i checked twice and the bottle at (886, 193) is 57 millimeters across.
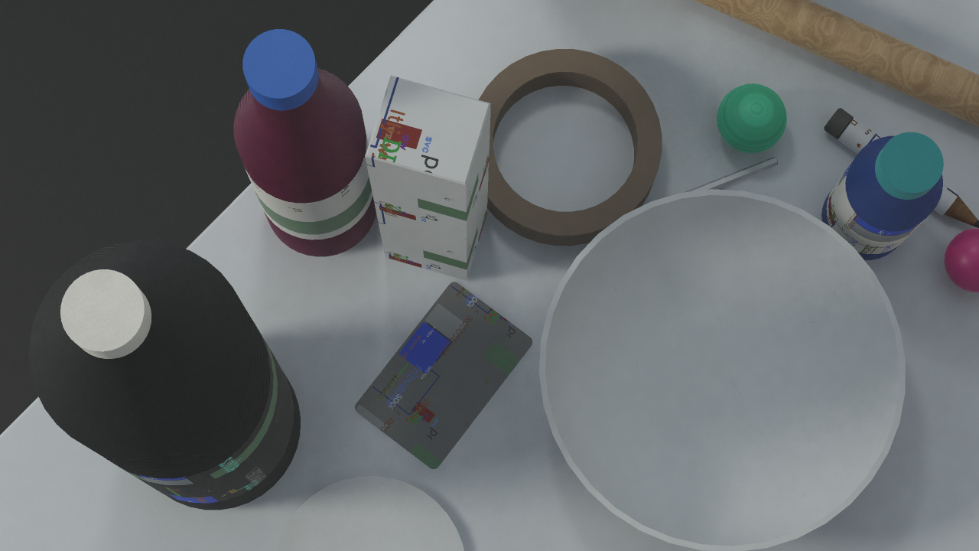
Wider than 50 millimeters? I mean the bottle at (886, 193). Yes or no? Yes
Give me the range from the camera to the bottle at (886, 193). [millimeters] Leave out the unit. 1163
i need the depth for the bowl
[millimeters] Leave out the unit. 1256
